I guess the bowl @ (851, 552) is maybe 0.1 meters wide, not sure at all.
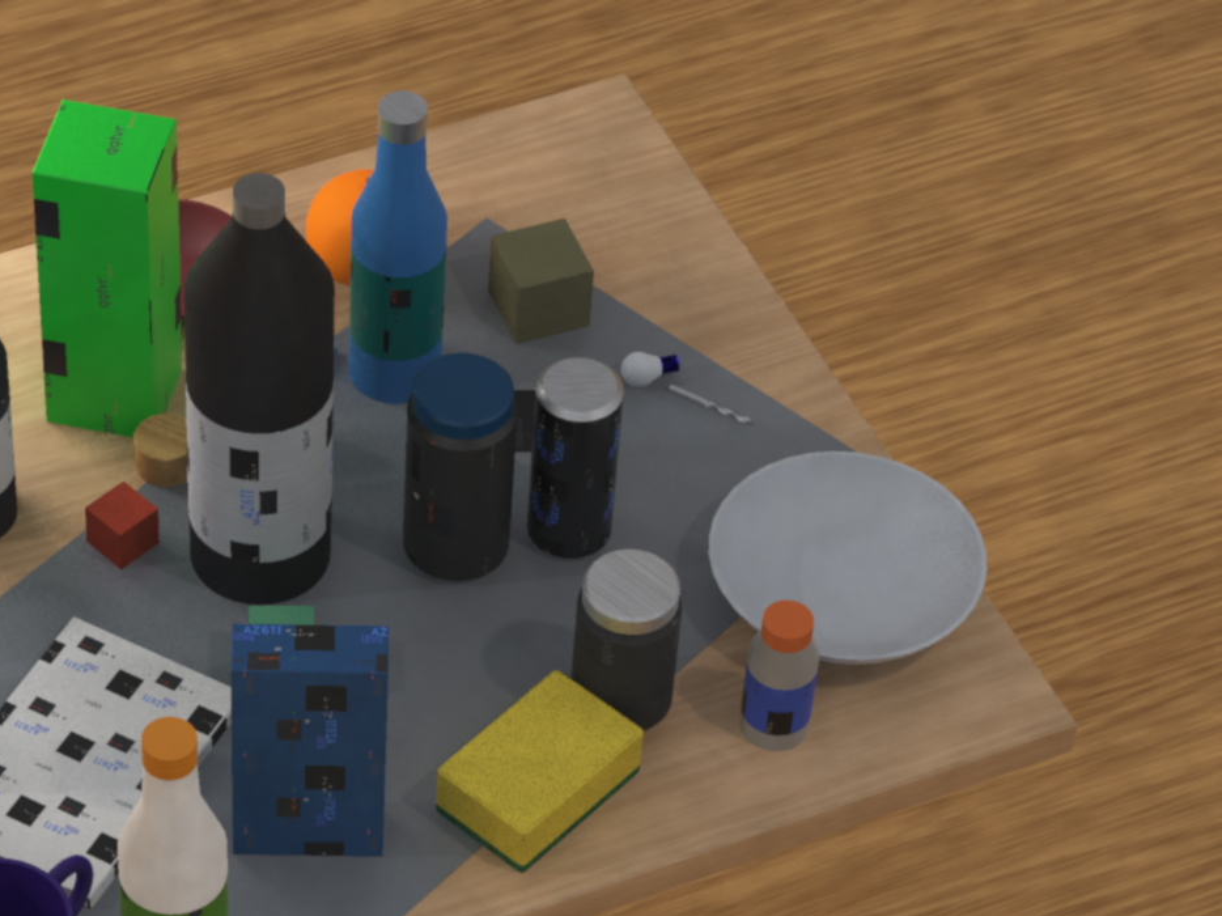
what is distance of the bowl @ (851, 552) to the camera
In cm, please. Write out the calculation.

True span ≈ 16.6 cm
Opposite edges: (726, 498), (968, 612)
Span in the image = √((968 - 726)² + (612 - 498)²) = 268 px
Focal length ≈ 4290 px
Depth = focal length · true span / span in the image = 4290 · 16.6 / 268 = 265.7 cm
